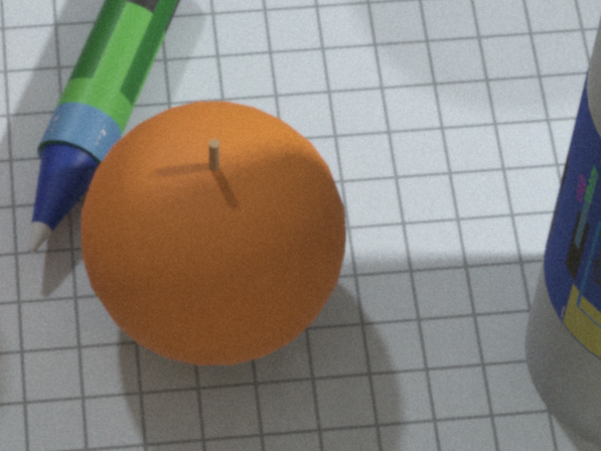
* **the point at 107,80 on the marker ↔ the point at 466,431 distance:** 13.2 centimeters
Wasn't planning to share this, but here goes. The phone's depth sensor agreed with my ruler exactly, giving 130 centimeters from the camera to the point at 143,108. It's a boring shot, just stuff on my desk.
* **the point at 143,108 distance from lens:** 130 centimeters
